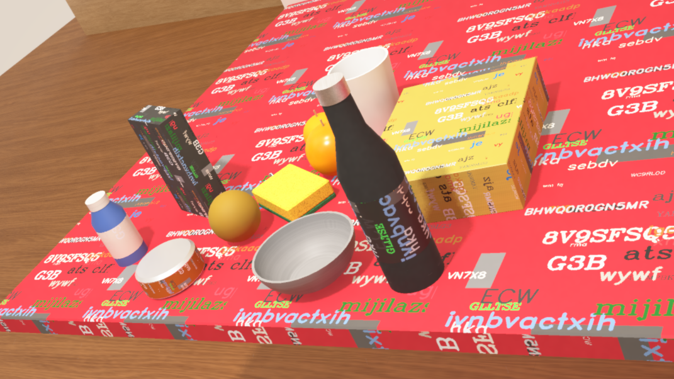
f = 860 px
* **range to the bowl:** 99.2 centimeters
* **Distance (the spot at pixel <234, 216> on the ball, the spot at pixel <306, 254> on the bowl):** 11.7 centimeters
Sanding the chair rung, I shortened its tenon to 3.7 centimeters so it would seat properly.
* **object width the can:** 8.2 centimeters
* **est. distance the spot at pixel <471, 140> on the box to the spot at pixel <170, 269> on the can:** 38.7 centimeters
